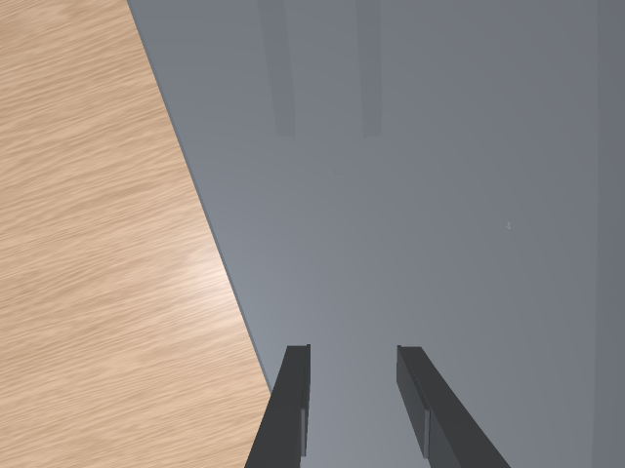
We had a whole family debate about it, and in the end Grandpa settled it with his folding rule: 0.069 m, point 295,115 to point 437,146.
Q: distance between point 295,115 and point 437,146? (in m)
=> 0.069 m.
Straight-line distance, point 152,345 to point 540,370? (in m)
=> 1.06 m.
